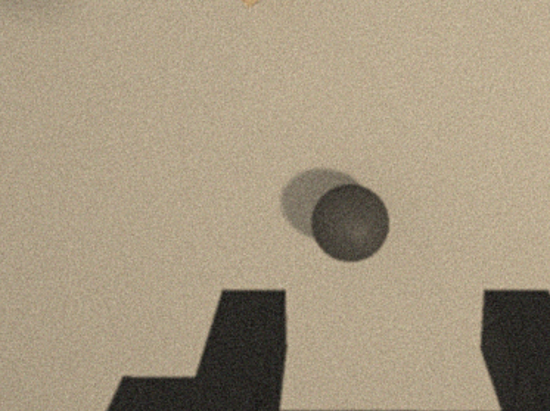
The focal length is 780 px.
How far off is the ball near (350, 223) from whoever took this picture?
Around 401 millimetres.

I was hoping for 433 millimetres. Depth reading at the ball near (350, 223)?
About 401 millimetres from the camera.

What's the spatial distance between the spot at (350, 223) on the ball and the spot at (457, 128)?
Looks like 83 millimetres.

